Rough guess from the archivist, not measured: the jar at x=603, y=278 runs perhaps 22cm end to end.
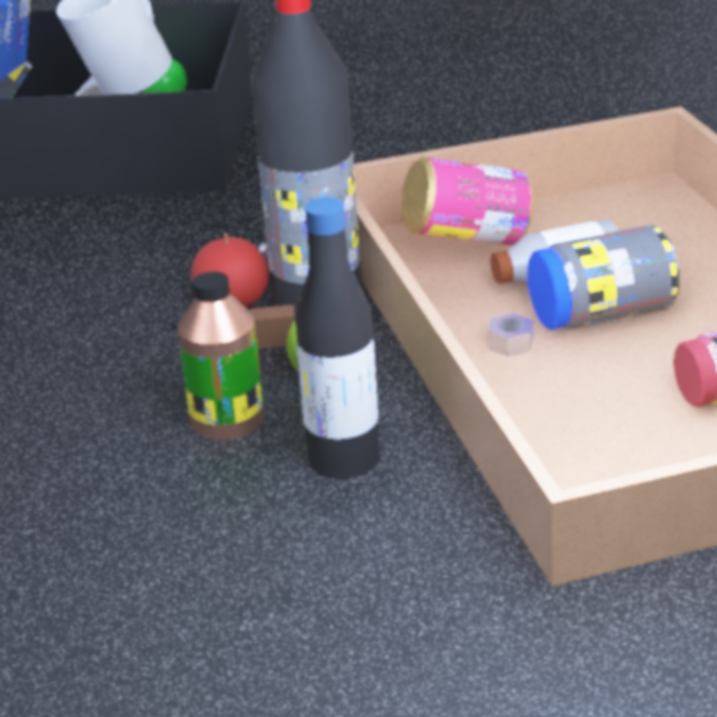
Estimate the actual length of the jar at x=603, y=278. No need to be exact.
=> I make the jar at x=603, y=278 about 13cm.
